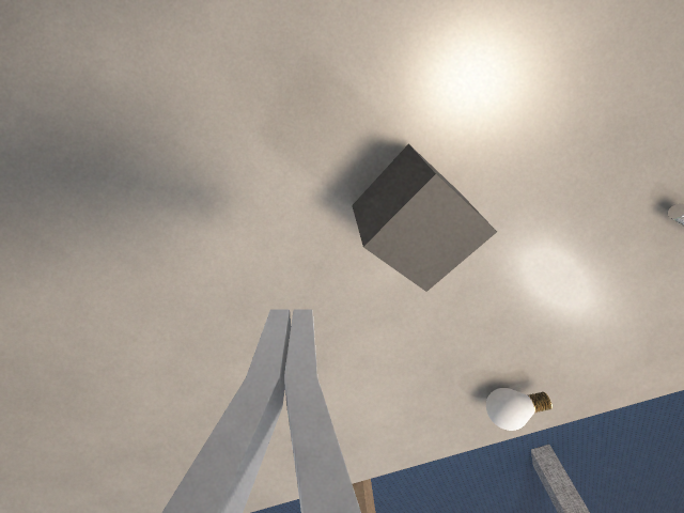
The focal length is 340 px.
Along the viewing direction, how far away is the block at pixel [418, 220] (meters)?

approximately 0.122 m

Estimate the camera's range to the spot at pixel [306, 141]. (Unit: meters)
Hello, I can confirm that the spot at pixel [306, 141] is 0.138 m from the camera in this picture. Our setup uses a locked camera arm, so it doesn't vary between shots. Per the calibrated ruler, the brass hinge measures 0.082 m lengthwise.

0.138 m

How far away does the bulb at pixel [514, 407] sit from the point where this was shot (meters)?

approximately 0.224 m

